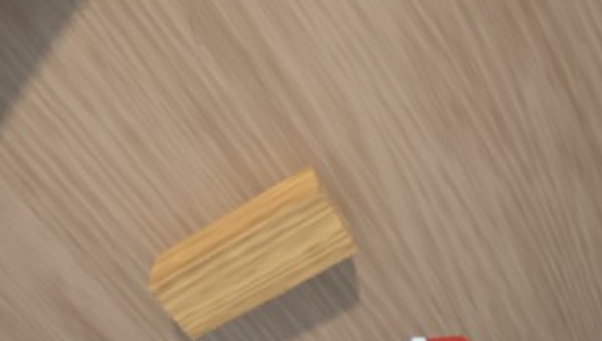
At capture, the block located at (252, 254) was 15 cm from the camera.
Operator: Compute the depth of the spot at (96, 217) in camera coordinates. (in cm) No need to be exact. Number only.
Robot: 16
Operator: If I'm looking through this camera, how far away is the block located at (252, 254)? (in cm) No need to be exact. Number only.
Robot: 15
